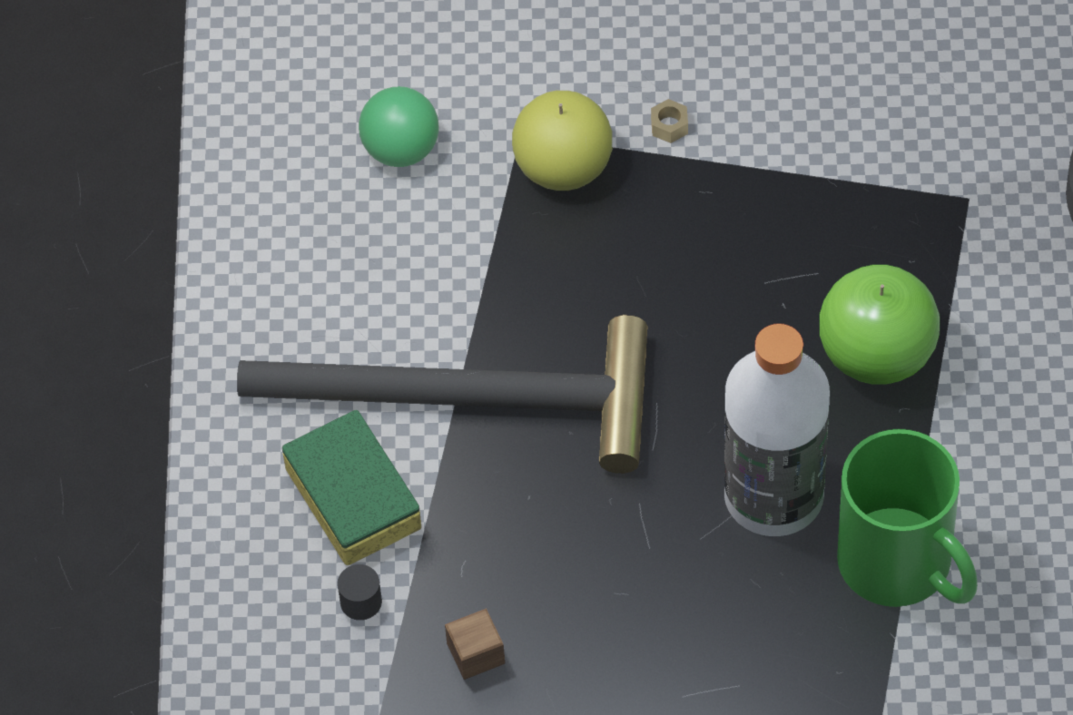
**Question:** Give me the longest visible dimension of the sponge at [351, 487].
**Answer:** around 0.09 m

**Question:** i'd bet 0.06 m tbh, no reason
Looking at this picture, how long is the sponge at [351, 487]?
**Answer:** around 0.09 m

